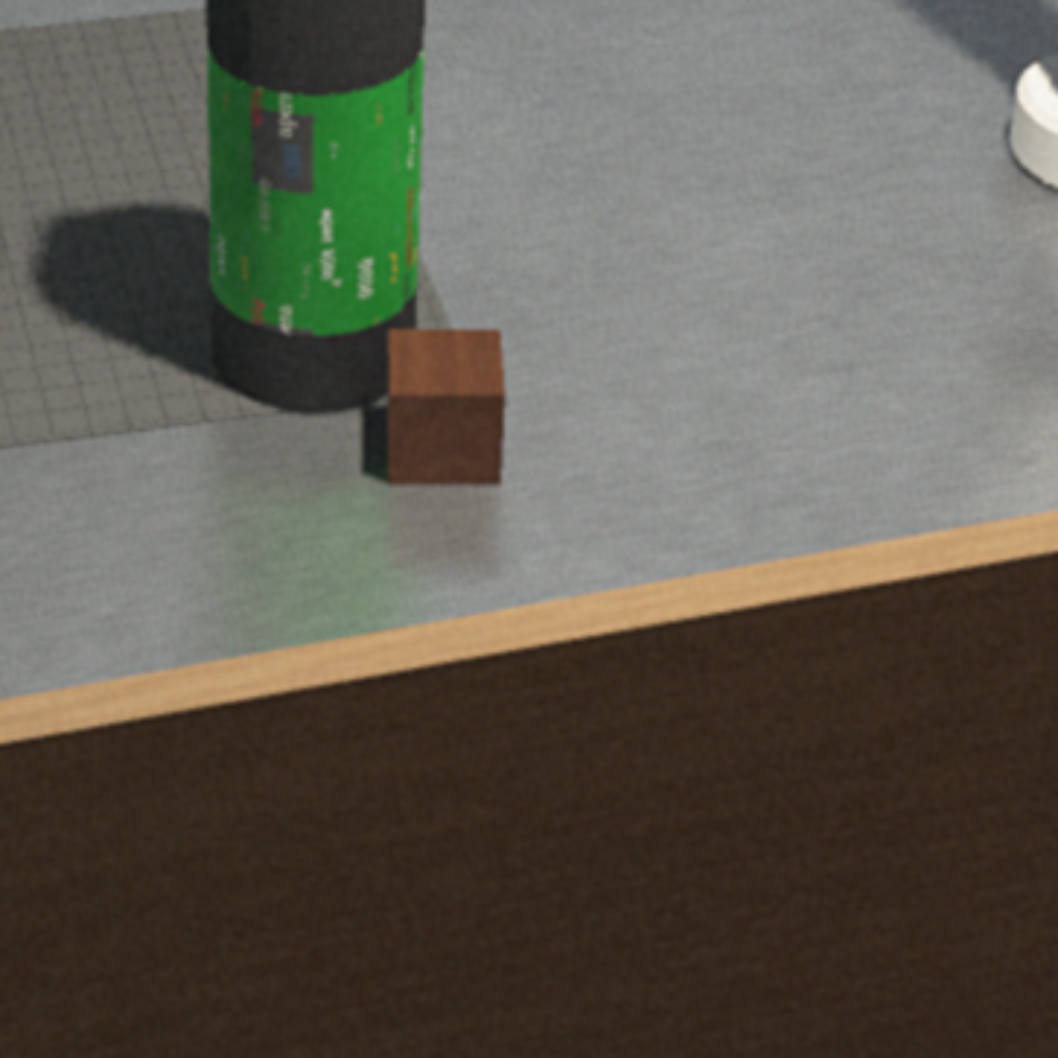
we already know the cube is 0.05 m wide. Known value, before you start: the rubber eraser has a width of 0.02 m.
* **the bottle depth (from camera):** 1.43 m
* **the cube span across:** 0.05 m
